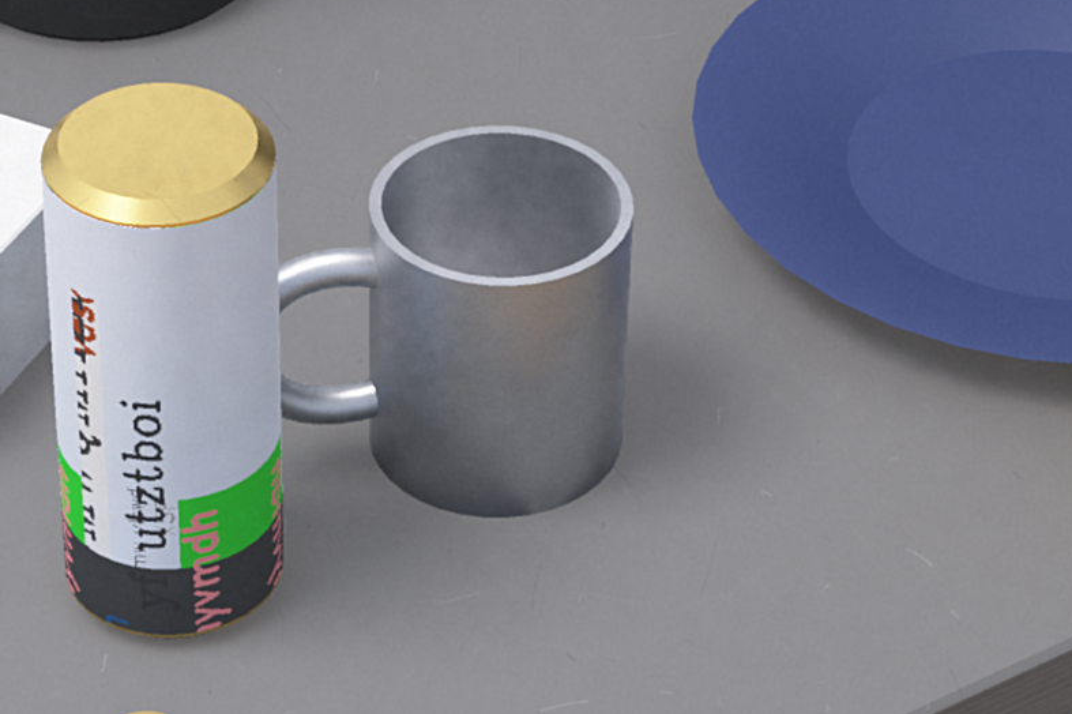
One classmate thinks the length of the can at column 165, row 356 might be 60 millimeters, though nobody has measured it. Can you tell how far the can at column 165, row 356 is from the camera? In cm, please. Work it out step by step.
True span ≈ 13.9 cm
Opposite edges: (156, 83), (171, 636)
Apparent span = sqrt((171 - 156)^2 + (636 - 83)^2) = 553 px
Focal length ≈ 3940 px
Depth = focal length * true span / apparent span = 3940 * 13.9 / 553 = 99.0 cm
